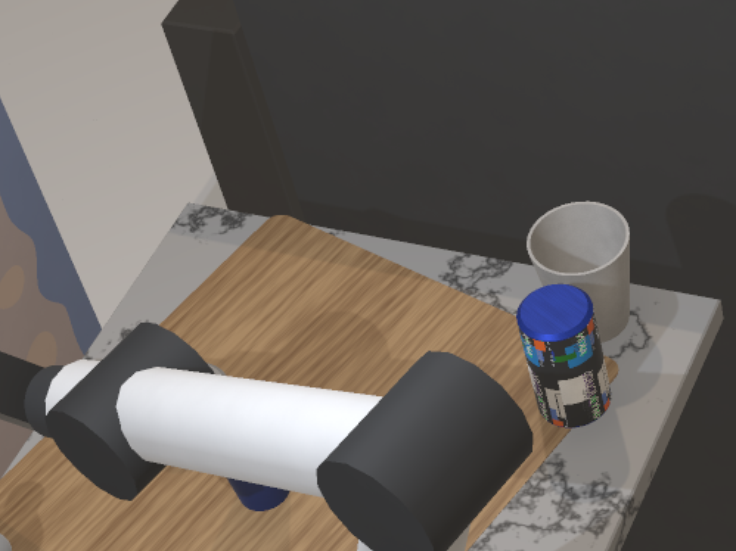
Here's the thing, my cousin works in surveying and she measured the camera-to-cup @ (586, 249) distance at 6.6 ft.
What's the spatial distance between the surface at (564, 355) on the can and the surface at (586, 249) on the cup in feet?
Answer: 0.6 ft
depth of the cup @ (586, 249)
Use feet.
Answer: That's 6.6 ft.
